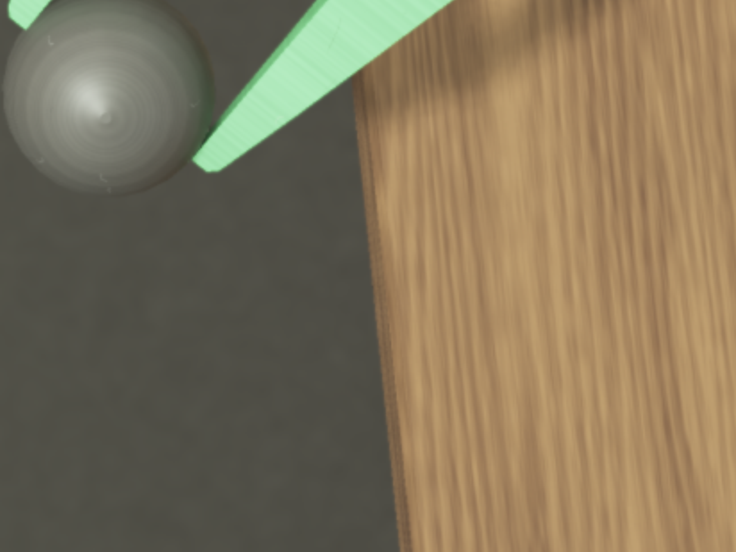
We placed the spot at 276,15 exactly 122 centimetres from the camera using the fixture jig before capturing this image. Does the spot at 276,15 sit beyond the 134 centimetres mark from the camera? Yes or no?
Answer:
No
